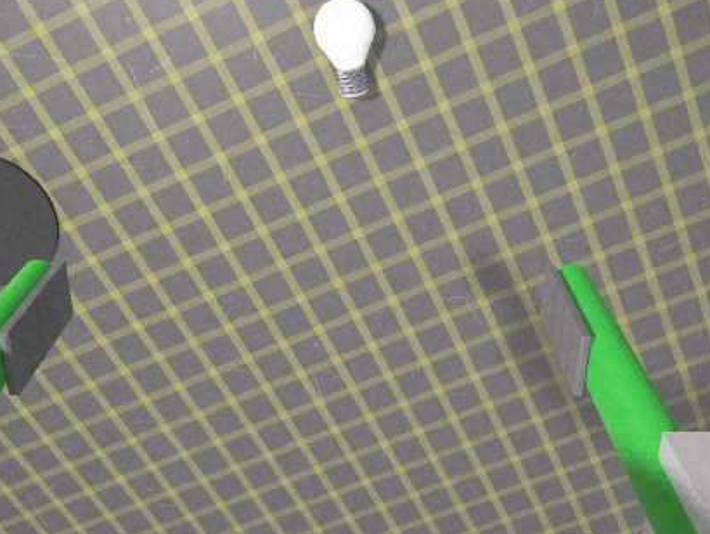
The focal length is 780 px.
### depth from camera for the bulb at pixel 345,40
419 millimeters

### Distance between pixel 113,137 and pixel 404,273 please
205 millimeters

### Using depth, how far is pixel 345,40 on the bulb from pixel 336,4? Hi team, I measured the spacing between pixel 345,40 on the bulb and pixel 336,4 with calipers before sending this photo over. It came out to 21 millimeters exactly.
21 millimeters

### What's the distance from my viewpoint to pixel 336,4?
428 millimeters

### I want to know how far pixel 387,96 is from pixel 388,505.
337 millimeters

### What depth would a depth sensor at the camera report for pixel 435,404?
590 millimeters

